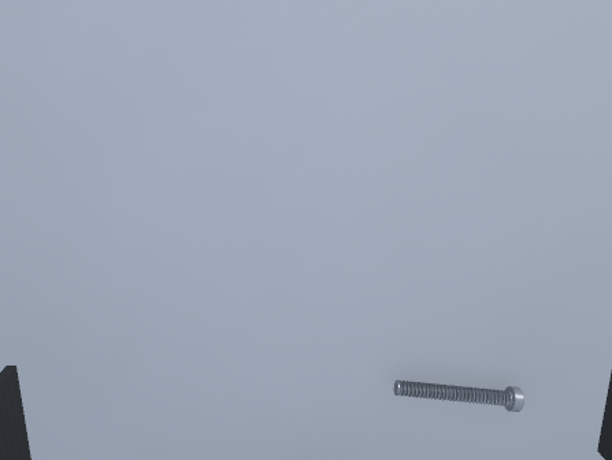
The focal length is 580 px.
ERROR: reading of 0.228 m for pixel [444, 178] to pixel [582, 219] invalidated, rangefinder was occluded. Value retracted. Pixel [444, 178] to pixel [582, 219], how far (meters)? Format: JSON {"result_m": 0.035}
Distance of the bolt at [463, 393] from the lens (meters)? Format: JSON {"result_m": 0.143}
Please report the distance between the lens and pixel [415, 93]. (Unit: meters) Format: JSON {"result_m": 0.127}
